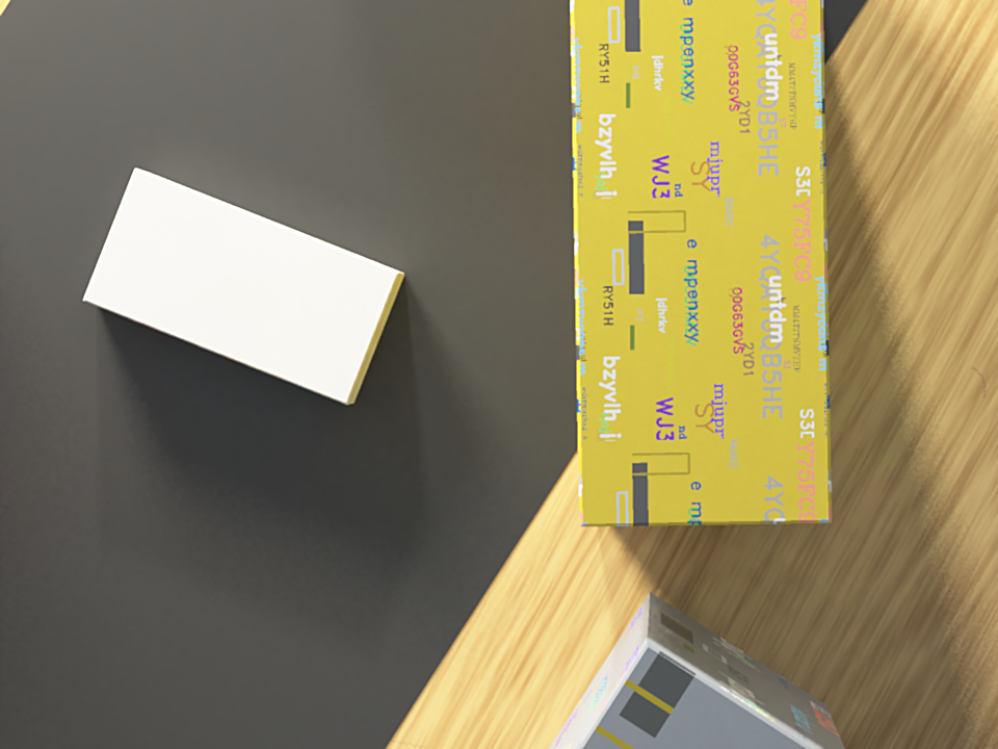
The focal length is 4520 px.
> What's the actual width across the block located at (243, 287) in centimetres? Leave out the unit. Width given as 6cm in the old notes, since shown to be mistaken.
4
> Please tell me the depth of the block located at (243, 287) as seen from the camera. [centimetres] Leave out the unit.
128
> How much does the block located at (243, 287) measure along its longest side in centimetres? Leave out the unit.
8
